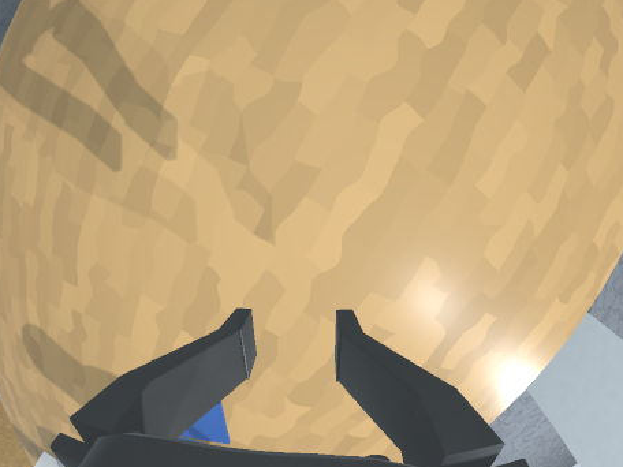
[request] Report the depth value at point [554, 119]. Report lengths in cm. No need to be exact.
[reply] roughly 12 centimetres
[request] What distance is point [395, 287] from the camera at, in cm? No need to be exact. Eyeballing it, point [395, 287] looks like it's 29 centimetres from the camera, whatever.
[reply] roughly 15 centimetres
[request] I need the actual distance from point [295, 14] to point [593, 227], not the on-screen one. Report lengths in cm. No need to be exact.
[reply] roughly 23 centimetres
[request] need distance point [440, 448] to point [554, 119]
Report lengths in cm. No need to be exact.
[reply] roughly 18 centimetres
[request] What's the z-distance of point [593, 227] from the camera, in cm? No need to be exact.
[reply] roughly 14 centimetres
